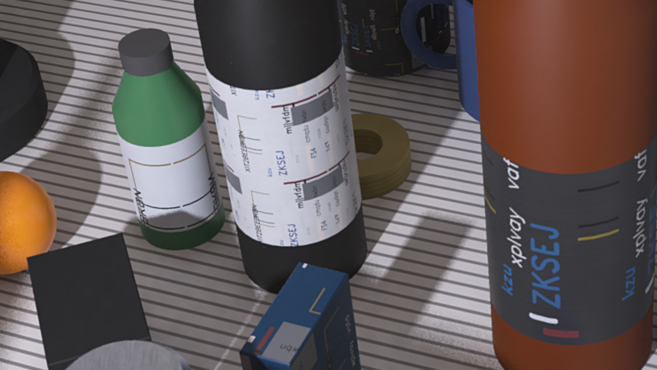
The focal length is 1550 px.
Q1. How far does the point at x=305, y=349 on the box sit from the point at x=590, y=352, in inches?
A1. About 6.1 in

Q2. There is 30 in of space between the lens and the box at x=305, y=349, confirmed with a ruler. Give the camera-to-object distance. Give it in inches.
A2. 30 in

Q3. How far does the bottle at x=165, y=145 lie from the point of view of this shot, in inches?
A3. About 35.5 in

